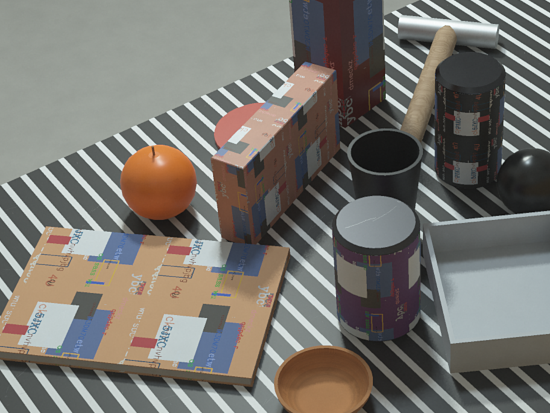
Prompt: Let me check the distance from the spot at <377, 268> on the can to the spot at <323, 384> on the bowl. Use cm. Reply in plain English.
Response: About 11 centimeters.

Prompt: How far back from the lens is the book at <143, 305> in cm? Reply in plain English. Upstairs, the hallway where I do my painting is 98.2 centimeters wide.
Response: It's about 119.3 centimeters away.

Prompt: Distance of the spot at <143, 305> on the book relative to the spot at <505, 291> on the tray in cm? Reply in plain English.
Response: Looks like 32.5 centimeters.

